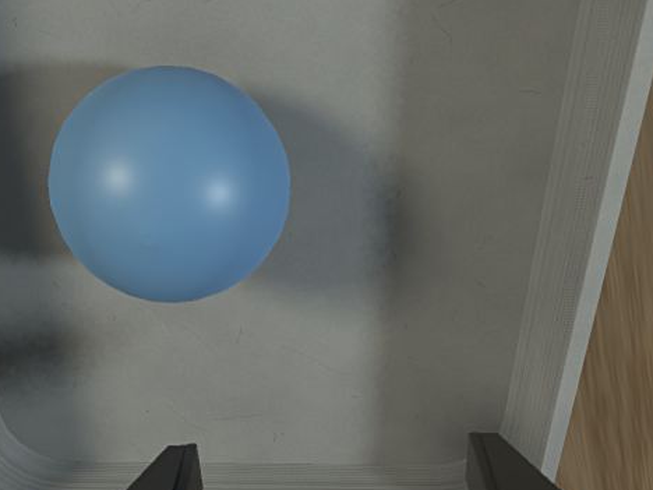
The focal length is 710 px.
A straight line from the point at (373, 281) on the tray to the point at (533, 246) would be 5 cm long.
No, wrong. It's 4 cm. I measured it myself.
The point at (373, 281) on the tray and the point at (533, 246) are 4 cm apart.
